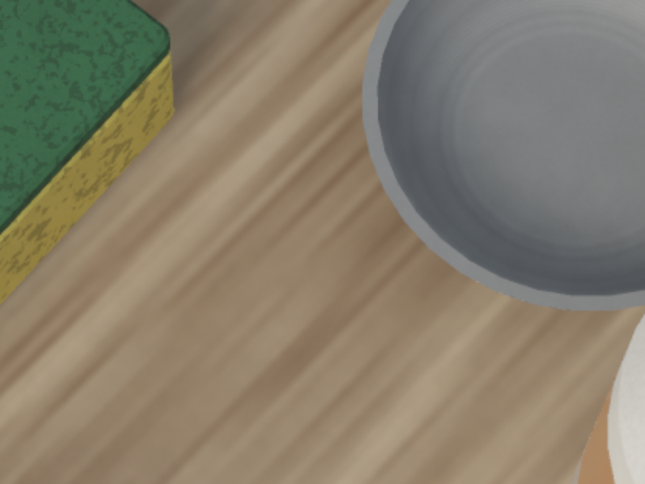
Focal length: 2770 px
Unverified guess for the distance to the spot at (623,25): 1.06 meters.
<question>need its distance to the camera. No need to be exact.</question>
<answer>0.57 meters.</answer>
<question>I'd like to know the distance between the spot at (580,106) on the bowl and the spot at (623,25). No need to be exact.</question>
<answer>0.02 meters.</answer>
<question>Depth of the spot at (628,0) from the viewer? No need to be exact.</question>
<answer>0.57 meters.</answer>
